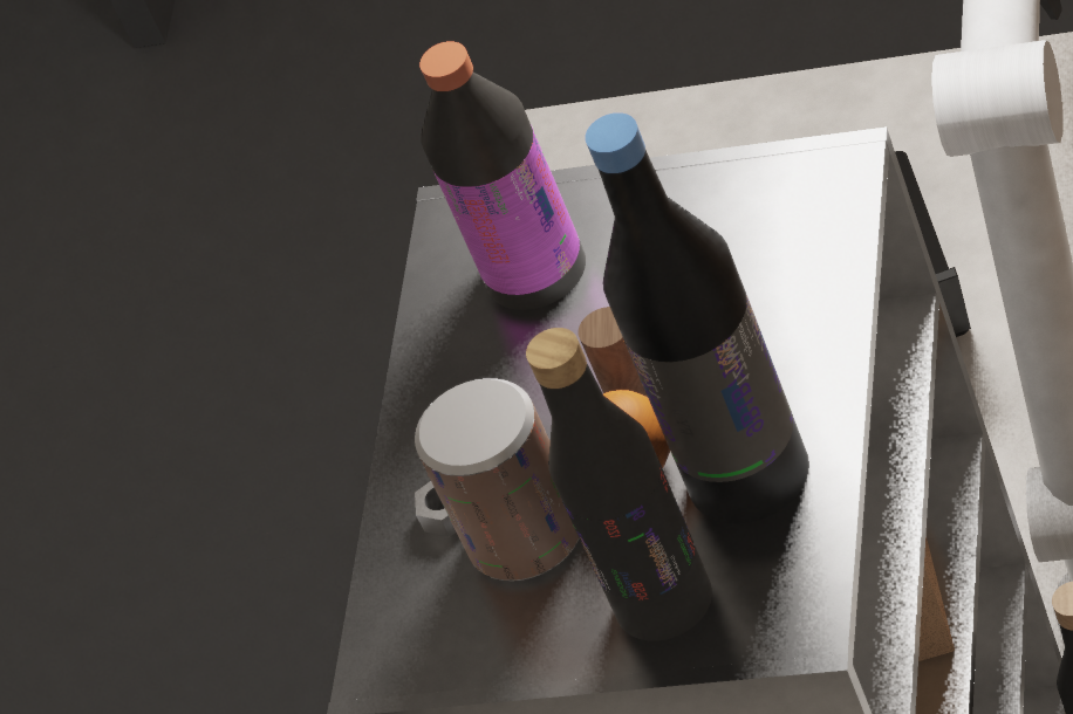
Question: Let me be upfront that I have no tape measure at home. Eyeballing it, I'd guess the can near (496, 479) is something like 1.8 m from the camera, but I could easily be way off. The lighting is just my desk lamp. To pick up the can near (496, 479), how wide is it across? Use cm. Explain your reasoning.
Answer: Depth ≈ 238.1 cm
Endpoints: (444, 507), (549, 455)
Size in pixels = √((549 - 444)² + (507 - 455)²) = 117 px
Focal length ≈ 4030 px
Actual size = depth × size in pixels / focal length = 238.1 × 117 / 4030 = 6.9 cm
